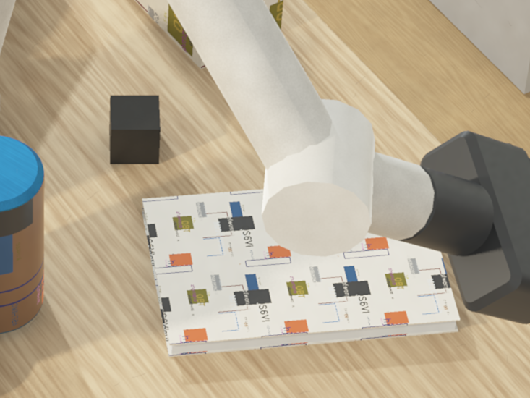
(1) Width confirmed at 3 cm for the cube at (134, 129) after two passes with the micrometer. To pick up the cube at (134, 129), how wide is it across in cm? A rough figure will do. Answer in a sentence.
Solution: The cube at (134, 129) measures 3 cm across.
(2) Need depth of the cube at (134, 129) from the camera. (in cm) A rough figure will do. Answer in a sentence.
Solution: The cube at (134, 129) is at a depth of 167 cm.
